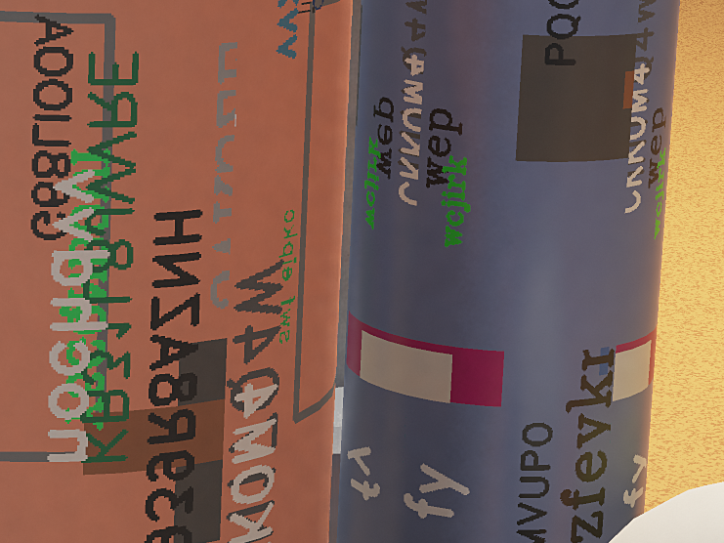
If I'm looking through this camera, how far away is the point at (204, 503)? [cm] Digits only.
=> 40.3
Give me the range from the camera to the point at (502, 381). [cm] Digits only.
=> 49.4
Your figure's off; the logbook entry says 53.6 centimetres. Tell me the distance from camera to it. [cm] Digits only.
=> 53.6
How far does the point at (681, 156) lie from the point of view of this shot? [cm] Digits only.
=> 110.2
